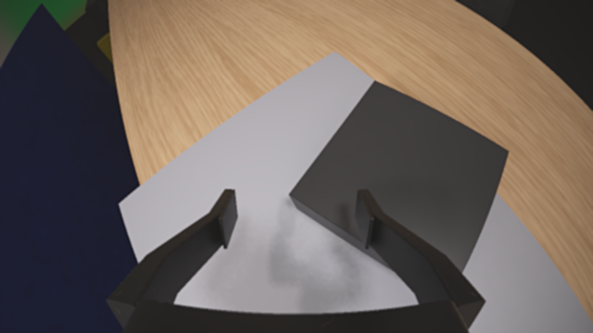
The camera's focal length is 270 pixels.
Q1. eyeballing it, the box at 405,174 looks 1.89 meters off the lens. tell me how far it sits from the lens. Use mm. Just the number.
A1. 203

